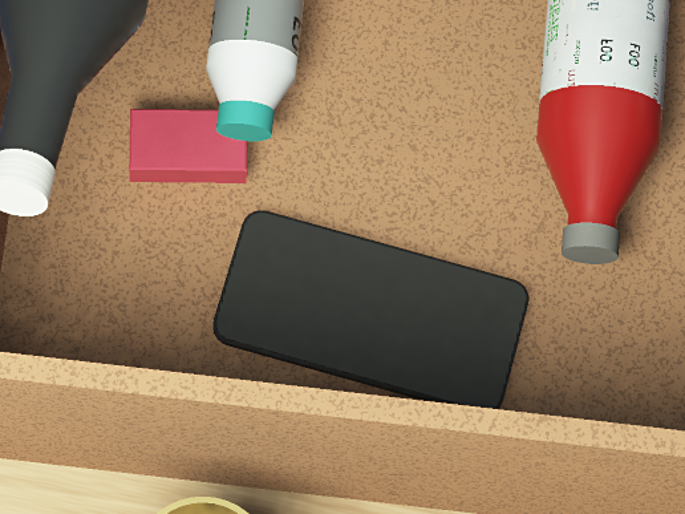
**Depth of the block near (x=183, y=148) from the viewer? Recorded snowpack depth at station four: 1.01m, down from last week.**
1.43m

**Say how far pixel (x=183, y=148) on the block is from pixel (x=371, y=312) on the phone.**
0.13m

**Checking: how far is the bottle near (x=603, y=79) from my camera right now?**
1.41m

